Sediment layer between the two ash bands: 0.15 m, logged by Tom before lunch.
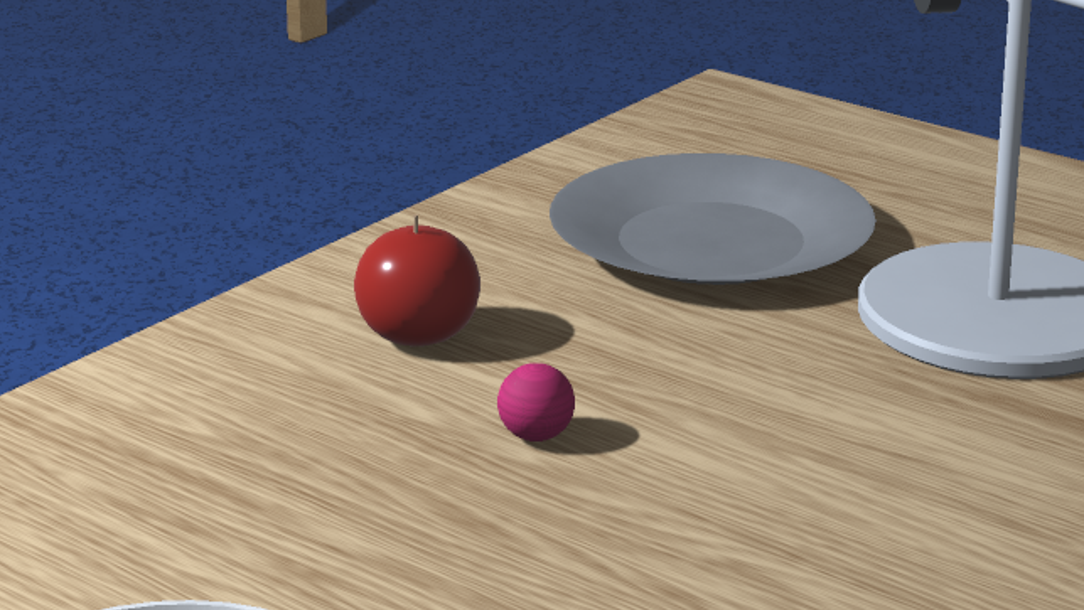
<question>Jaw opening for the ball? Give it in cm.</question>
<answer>Something like 3.8 centimeters.</answer>
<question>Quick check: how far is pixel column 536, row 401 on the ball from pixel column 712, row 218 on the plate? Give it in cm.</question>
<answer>My estimate is 31.3 centimeters.</answer>
